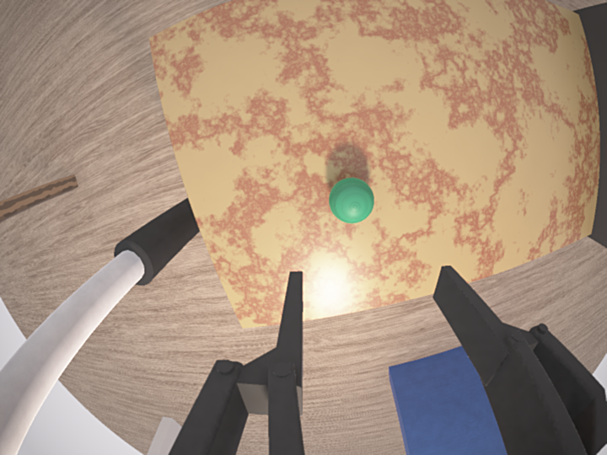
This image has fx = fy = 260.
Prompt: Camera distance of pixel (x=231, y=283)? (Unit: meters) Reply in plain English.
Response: Around 0.4 m.

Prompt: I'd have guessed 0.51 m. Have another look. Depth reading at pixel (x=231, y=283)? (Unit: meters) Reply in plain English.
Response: 0.4 m.

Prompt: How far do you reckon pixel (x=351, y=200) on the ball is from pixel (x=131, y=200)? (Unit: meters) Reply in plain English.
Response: Roughly 1.21 m.

